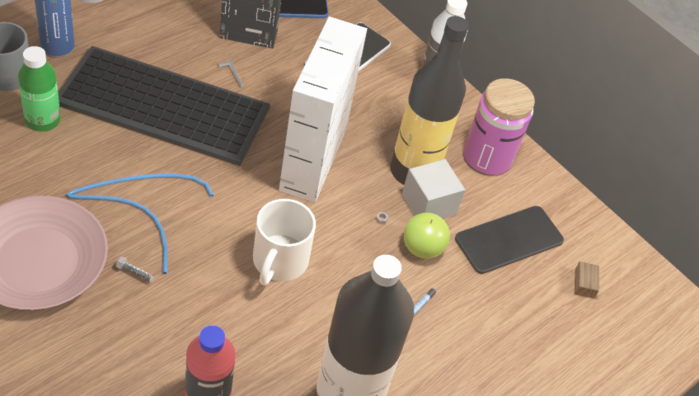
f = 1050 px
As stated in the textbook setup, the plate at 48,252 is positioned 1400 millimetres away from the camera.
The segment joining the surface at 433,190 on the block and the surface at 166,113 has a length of 417 millimetres.
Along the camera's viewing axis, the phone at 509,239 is 1518 millimetres out.
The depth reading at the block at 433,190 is 1487 millimetres.
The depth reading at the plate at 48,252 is 1400 millimetres.
